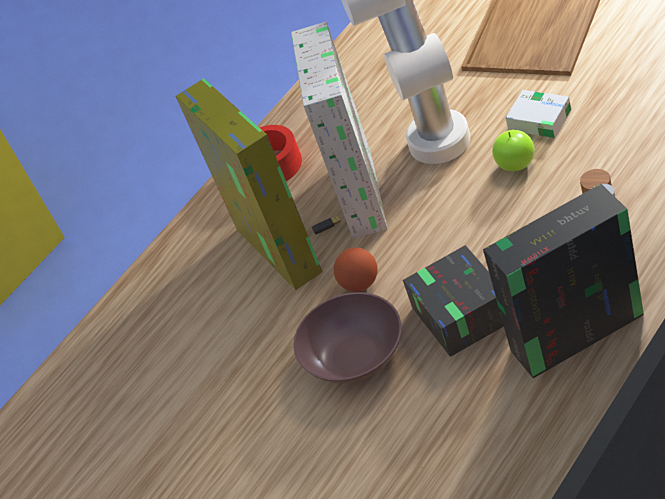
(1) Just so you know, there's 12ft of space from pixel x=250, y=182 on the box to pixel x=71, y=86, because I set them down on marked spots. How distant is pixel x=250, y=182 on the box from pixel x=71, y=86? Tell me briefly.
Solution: 12ft, as you mentioned.
